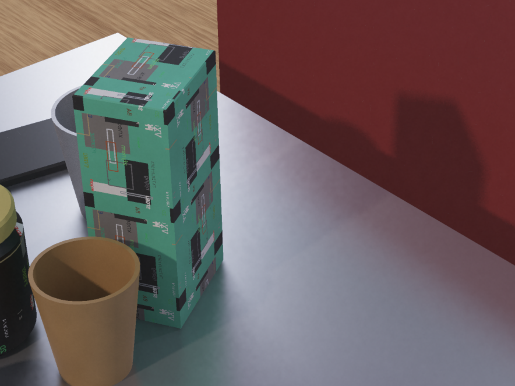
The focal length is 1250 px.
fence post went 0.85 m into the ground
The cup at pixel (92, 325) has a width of 0.062 m.
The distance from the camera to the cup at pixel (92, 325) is 0.768 m.
